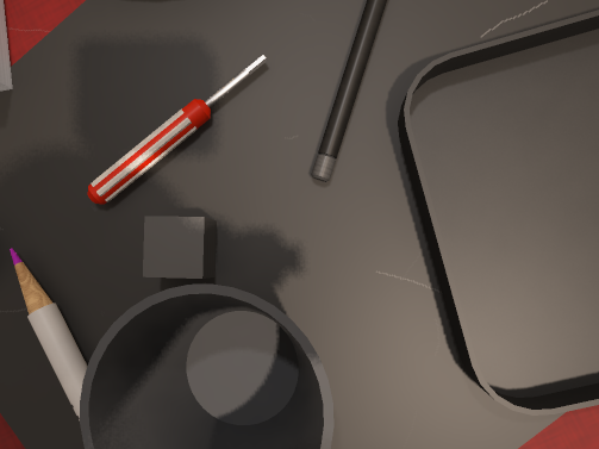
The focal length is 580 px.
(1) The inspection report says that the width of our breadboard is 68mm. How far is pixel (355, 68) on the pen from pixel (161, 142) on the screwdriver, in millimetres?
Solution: 90mm
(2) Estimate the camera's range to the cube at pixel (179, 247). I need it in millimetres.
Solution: 235mm
